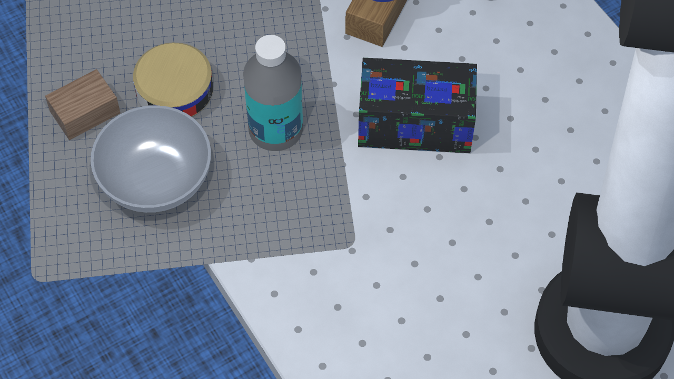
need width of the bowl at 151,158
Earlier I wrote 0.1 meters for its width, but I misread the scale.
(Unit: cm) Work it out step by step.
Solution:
Depth ~ 149.8 cm
Edges: (90, 158), (210, 158)
Size in the image = 210 - 90 = 120 px
Focal length ~ 1430 px
Actual size = depth * size in the image / focal length = 149.8 * 120 / 1430 = 12.6 cm
